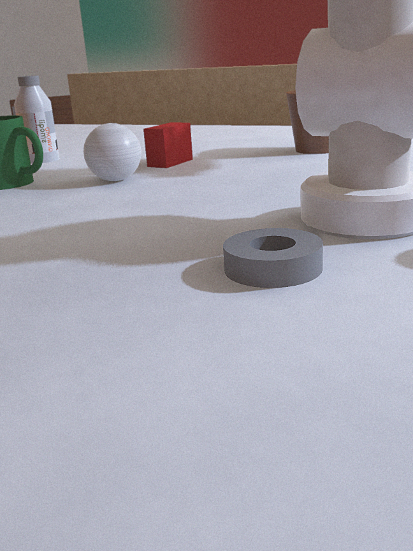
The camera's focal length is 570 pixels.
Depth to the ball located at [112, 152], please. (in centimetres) Approx. 66.2 cm
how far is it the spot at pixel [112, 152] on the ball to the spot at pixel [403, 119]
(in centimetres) Approx. 35.8 cm
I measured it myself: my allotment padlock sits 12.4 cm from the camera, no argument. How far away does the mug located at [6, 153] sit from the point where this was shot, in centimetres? Approx. 68.6 cm
